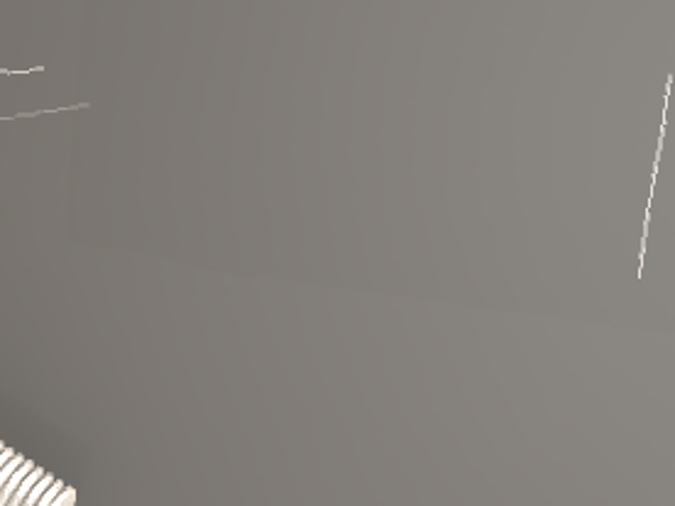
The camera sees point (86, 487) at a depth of 9.7 inches.
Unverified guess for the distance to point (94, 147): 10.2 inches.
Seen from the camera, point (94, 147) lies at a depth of 9.7 inches.
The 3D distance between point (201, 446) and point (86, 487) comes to 1.1 inches.
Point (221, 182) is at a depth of 9.5 inches.
